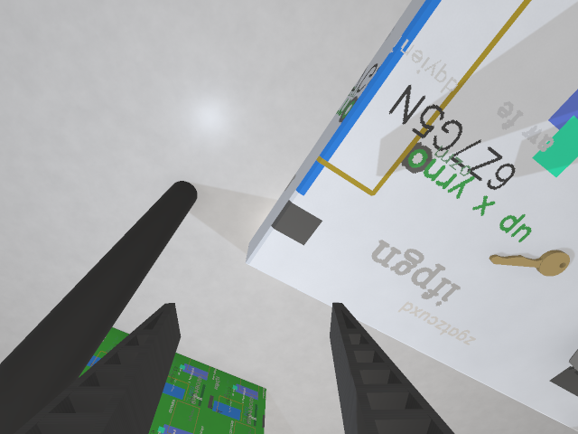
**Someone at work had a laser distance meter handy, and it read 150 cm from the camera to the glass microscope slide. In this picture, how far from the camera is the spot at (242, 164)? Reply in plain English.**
Roughly 98.4 cm from the viewpoint.

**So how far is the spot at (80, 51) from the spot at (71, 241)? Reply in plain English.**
approx 63 cm

